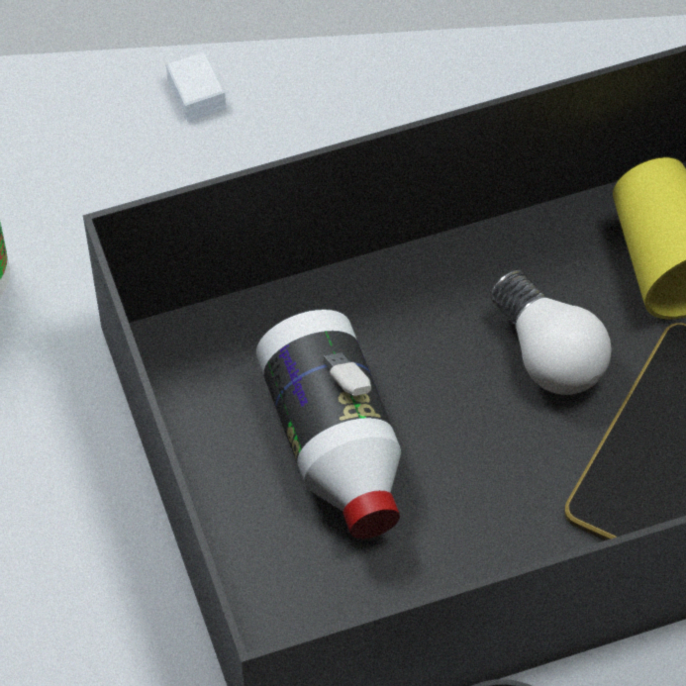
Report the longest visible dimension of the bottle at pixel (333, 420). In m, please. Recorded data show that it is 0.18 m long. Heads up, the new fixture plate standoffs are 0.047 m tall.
0.18 m
